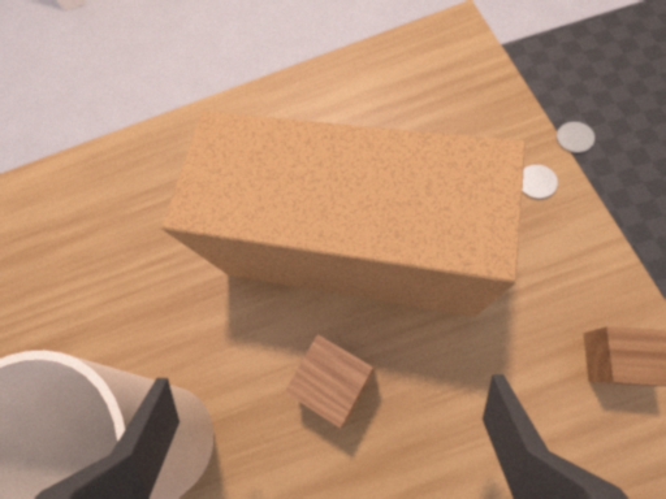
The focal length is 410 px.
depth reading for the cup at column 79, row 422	19.7 centimeters.
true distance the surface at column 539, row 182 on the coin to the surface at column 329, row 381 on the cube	16.6 centimeters.
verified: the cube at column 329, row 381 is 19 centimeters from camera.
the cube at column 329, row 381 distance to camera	19 centimeters.
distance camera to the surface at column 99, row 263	26.1 centimeters.
